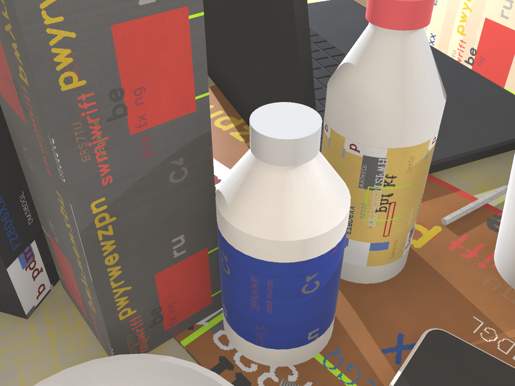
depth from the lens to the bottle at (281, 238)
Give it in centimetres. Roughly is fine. 22
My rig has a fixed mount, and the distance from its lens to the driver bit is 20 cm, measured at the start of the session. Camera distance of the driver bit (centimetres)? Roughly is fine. 20
